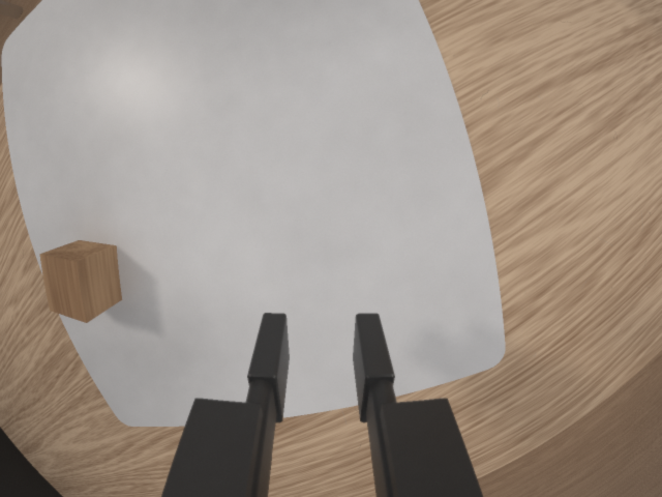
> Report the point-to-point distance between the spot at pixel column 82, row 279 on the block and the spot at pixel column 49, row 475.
50.9 centimetres
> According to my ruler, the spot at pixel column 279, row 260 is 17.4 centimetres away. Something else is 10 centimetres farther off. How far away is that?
27.4 centimetres
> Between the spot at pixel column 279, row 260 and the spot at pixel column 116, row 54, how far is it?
17 centimetres
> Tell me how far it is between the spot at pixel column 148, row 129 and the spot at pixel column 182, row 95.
2.9 centimetres
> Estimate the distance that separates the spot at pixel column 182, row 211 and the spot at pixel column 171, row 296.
5.5 centimetres
